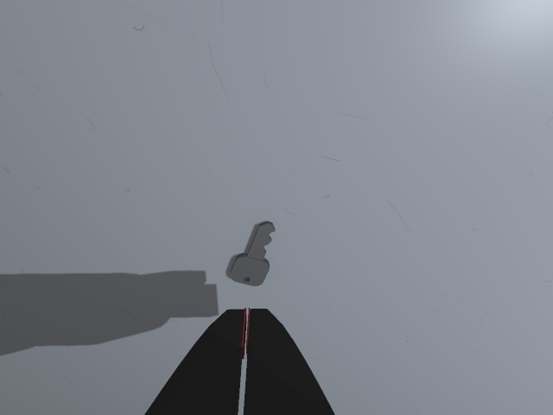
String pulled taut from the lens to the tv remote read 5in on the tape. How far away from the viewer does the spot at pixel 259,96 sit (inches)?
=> That's 4.6in.
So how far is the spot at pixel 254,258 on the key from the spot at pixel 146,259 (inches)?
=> roughly 2.3in
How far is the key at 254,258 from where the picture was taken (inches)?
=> That's 6.2in.
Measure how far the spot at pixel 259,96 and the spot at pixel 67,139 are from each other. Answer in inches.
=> The distance is about 3.2in.
